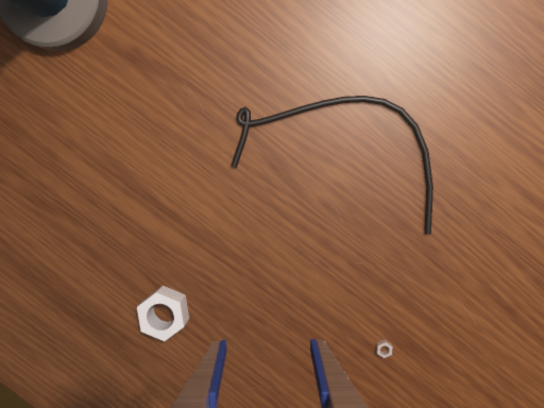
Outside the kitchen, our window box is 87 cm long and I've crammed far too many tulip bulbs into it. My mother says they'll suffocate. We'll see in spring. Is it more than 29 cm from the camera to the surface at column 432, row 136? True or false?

true

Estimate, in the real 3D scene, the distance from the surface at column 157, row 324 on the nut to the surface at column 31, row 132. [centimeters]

20.4 cm

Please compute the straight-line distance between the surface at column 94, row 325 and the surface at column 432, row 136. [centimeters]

34.8 cm

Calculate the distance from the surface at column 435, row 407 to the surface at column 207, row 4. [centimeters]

40.7 cm

